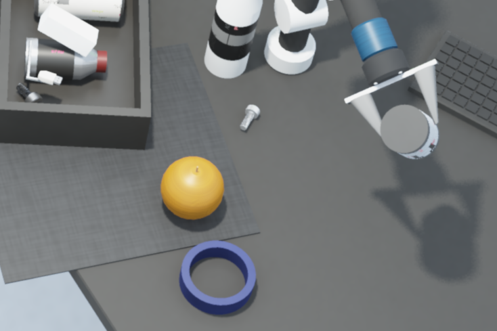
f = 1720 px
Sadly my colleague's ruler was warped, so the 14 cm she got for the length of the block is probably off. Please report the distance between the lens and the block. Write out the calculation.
Actual size ≈ 8.0 cm
Edges: (42, 14), (94, 45)
Apparent size = √((94 − 42)² + (45 − 14)²) = 61 px
Depth = focal length × actual size / apparent size = 1720 × 8.0 / 61 = 225.6 cm
